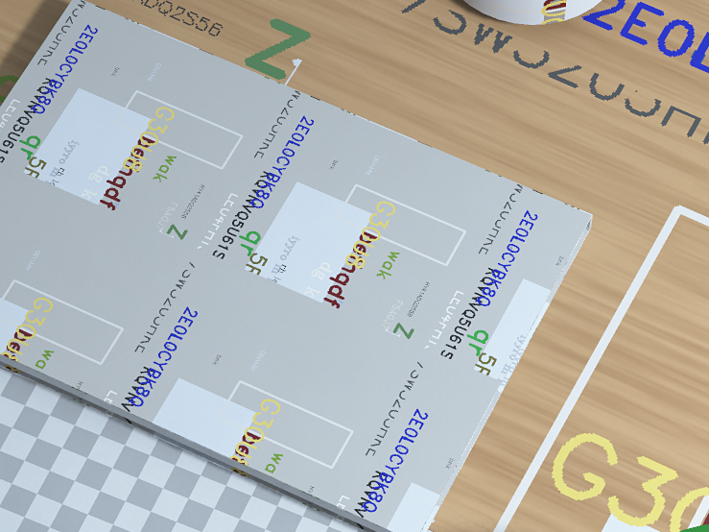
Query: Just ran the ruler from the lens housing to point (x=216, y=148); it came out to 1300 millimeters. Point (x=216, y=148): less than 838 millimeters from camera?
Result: No
